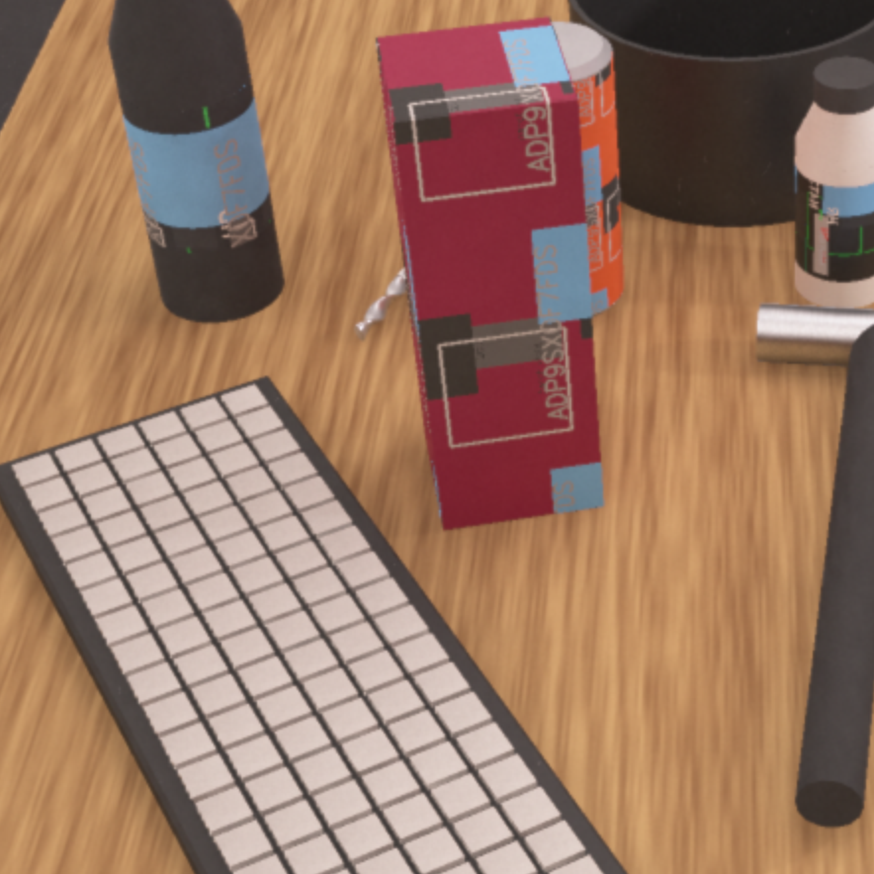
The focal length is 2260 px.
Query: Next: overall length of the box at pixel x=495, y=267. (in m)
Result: Estimated 0.208 m.
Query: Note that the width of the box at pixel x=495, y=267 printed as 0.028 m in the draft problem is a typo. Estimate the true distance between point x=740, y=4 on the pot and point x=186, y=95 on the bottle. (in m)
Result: About 0.353 m.
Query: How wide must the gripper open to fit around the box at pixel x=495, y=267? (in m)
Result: Looks like 0.072 m.
